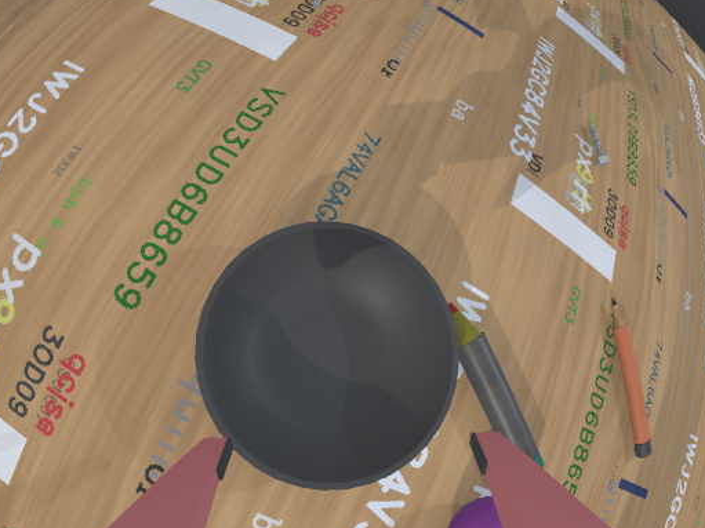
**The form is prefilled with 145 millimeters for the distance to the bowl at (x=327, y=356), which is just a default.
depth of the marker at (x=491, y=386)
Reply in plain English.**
The depth is 191 millimeters.

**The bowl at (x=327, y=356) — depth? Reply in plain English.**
Roughly 185 millimeters.

